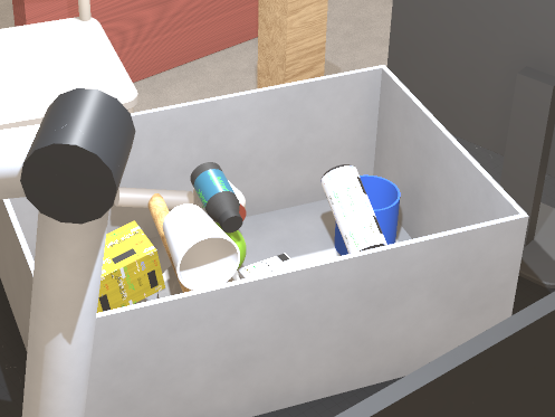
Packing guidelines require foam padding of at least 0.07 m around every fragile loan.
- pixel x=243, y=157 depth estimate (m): 1.87
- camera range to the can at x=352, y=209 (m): 1.74
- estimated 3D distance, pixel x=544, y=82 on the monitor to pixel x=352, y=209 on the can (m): 0.31
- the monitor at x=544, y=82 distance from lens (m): 1.73
